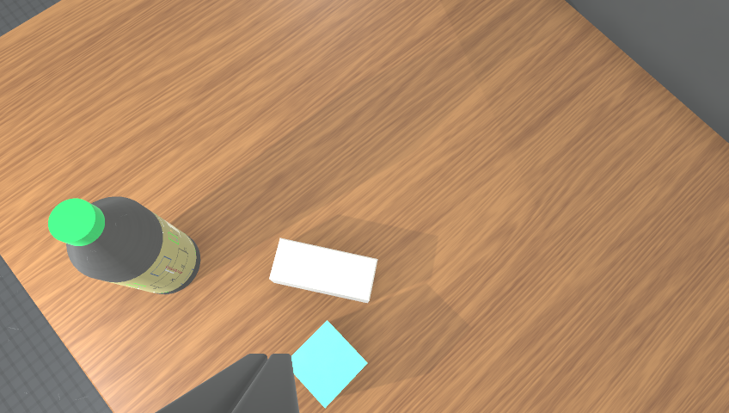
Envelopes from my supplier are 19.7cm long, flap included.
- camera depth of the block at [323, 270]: 44.1cm
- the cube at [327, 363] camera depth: 40.2cm
